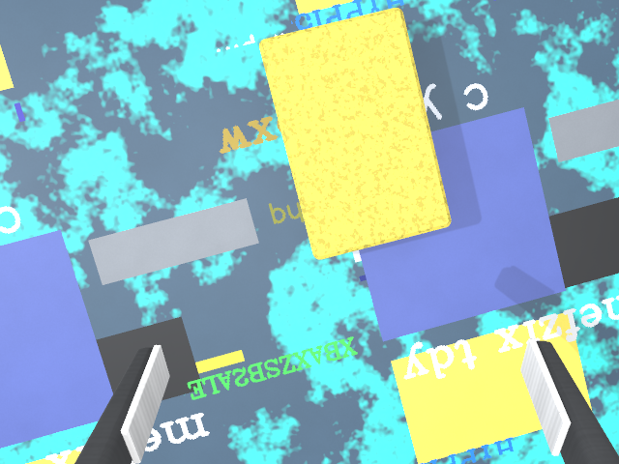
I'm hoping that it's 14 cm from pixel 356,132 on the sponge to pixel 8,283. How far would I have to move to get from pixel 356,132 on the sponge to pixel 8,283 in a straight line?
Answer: 20 cm
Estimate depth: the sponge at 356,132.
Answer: 25 cm
